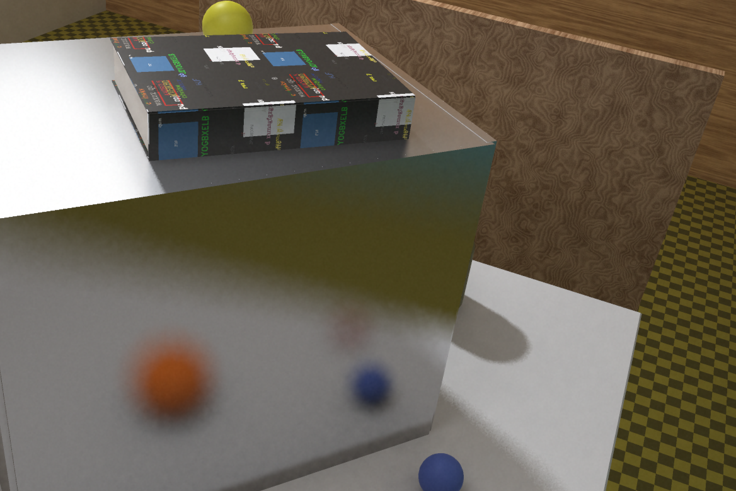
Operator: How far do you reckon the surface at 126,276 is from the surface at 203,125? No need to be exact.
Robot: Between the surface at 126,276 and the surface at 203,125, the distance is 11 centimetres.
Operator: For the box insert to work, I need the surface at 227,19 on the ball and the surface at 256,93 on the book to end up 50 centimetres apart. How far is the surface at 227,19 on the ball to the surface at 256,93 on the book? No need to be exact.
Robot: As the crow flies, the surface at 227,19 on the ball to the surface at 256,93 on the book is 15 centimetres.
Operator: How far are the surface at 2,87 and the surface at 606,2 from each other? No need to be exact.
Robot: The distance from the surface at 2,87 to the surface at 606,2 is 308 centimetres.
